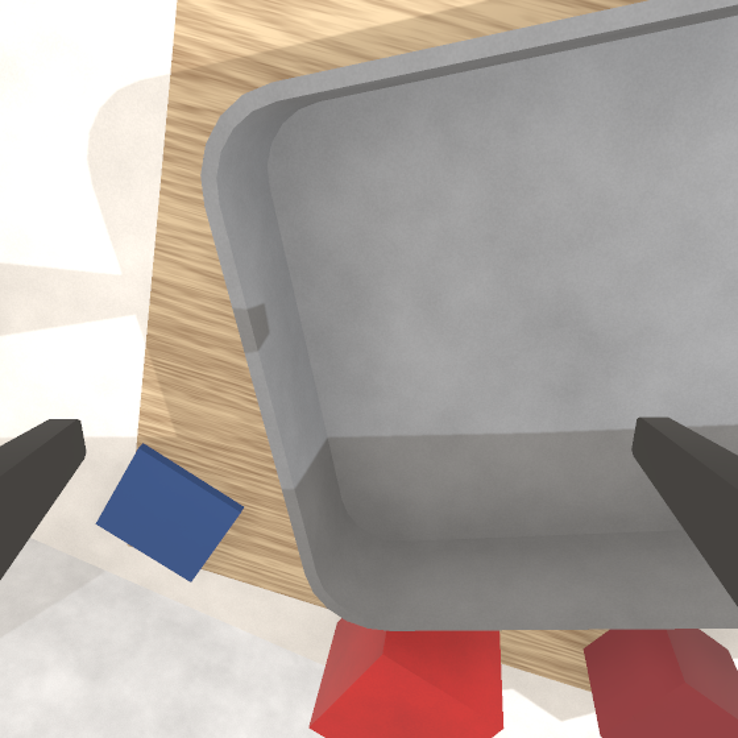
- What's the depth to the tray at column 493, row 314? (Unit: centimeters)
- 22.2 cm
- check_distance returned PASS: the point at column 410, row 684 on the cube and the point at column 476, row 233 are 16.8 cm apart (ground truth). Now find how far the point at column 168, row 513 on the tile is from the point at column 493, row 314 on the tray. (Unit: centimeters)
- 17.5 cm
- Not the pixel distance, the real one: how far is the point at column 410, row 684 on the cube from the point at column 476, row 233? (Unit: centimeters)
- 16.8 cm
